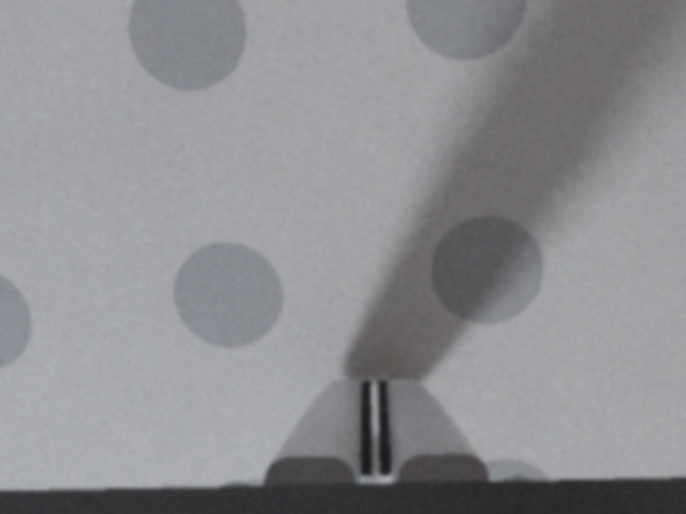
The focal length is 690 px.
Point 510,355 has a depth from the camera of 14.8 centimetres.
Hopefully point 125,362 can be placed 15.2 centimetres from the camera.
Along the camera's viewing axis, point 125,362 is 15.4 centimetres out.
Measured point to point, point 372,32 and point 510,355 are 7.3 centimetres apart.
